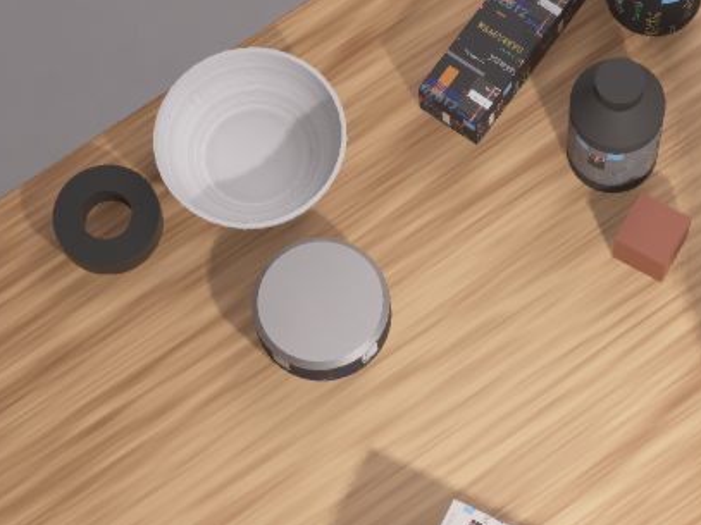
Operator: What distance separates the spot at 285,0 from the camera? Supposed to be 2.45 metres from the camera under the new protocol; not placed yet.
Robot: 2.55 metres
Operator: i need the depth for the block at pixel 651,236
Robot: 1.55 metres
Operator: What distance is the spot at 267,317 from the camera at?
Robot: 1.55 metres
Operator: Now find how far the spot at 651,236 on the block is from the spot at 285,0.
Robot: 1.06 metres
